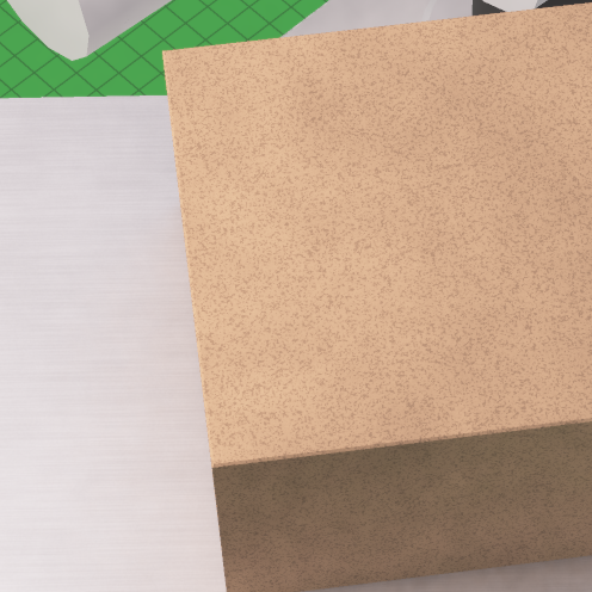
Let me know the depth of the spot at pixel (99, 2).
55.4 in or so.
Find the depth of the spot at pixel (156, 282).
The camera is 45.2 in from the spot at pixel (156, 282).
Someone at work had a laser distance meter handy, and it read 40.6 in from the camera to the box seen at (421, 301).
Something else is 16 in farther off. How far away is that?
Going by the figure you gave, it's 56.6 in.
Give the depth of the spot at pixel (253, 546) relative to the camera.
The depth is 41.2 in.
